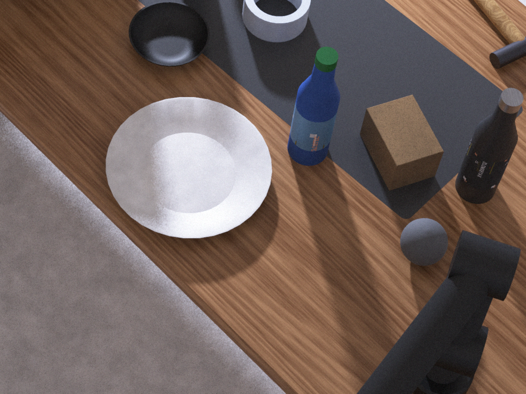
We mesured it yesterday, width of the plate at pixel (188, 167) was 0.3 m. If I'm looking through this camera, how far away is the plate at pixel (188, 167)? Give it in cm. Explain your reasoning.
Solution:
True span ≈ 30.0 cm (as stated)
Edge pixels: (105, 167), (271, 167)
Apparent span = 271 - 105 = 166 px
Focal length ≈ 1440 px
Depth = focal length · true span / apparent span = 1440 · 30.0 / 166 = 260.2 cm
